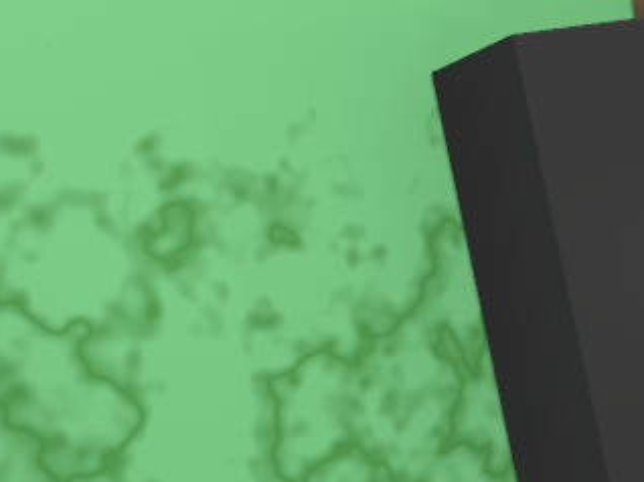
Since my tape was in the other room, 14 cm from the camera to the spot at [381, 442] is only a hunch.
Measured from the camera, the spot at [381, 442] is 17.6 cm away.
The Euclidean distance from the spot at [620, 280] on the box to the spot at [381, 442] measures 6.6 cm.
